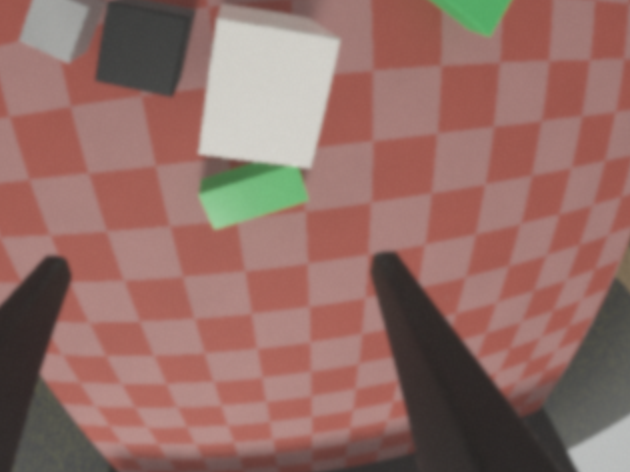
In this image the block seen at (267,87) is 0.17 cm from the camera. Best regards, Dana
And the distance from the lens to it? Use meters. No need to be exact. About 0.17 m, going by the photo. Is 0.17 cm a typo?
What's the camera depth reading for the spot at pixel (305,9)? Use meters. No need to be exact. 0.23 m
